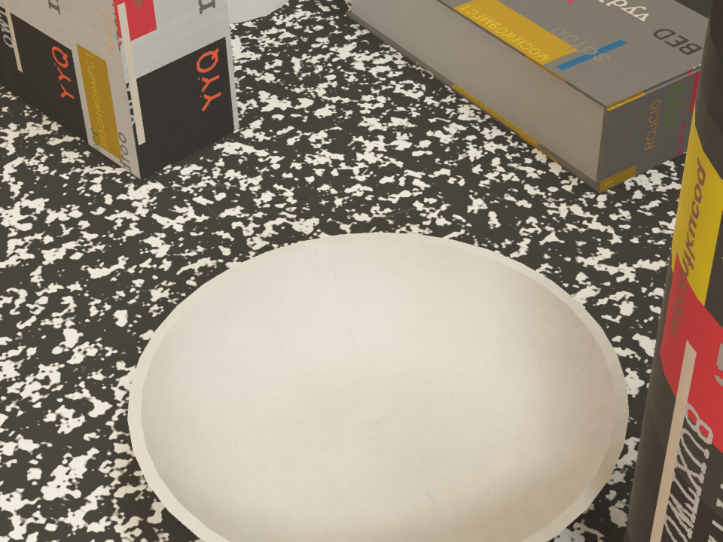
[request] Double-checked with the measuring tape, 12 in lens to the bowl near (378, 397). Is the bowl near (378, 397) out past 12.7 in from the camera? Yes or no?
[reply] No
